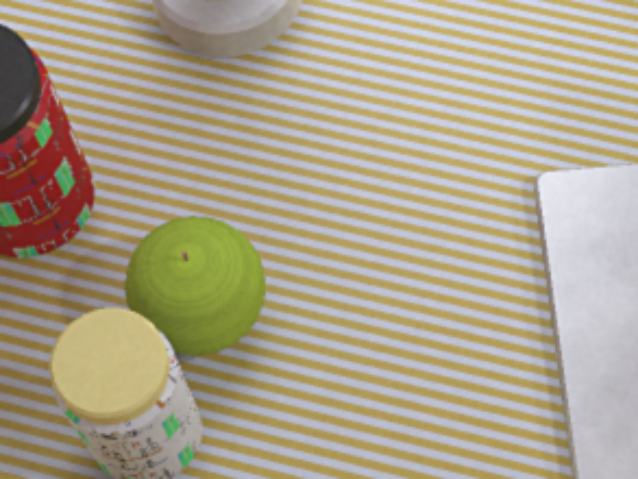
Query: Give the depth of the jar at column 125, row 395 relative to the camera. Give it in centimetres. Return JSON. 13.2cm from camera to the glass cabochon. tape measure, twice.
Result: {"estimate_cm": 77.5}
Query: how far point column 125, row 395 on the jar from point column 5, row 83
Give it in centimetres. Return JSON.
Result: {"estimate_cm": 18}
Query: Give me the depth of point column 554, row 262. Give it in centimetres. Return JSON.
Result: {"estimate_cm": 90.9}
